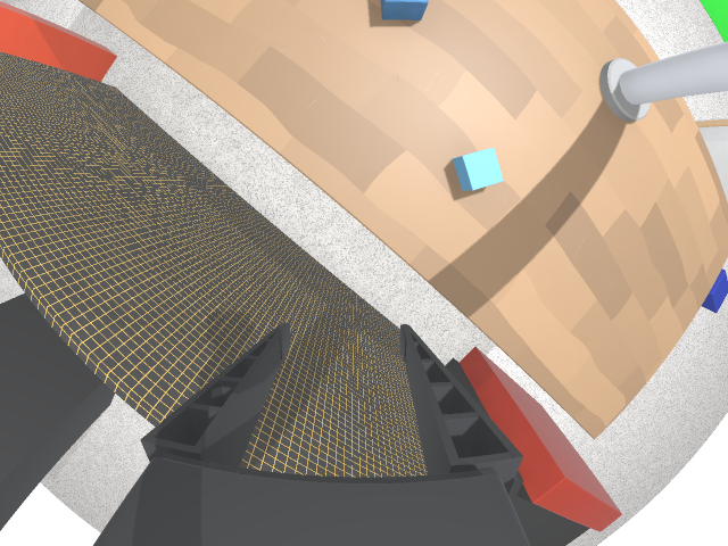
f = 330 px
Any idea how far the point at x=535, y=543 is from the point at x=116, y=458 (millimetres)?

~2520 mm

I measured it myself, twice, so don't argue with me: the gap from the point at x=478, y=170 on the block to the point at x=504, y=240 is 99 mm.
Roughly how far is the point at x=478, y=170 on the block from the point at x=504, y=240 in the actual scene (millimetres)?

I'll go with the given 99 mm.

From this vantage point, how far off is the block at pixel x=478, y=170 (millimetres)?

It's 307 mm away.

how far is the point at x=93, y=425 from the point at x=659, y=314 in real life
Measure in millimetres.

2746 mm

